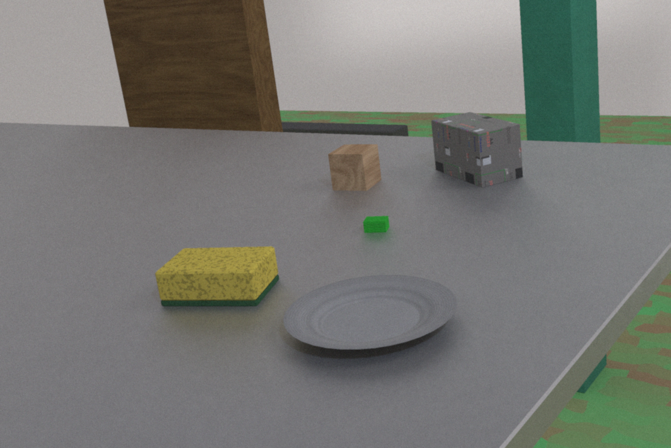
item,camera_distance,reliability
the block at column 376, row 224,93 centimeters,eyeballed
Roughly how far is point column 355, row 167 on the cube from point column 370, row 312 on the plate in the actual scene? 41.4 centimeters
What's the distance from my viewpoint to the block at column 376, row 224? 100.6 centimeters
